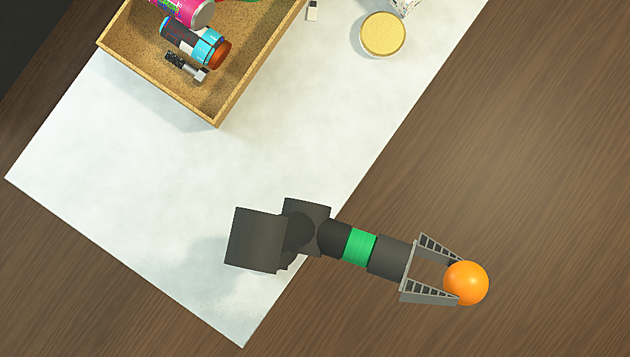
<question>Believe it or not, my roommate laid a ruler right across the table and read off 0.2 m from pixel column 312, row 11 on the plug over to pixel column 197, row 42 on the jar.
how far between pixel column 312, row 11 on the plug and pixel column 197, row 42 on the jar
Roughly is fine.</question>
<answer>0.2 m</answer>
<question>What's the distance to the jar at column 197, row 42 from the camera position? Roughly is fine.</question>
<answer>Roughly 1.8 m</answer>
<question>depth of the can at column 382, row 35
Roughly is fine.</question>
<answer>Roughly 1.9 m</answer>
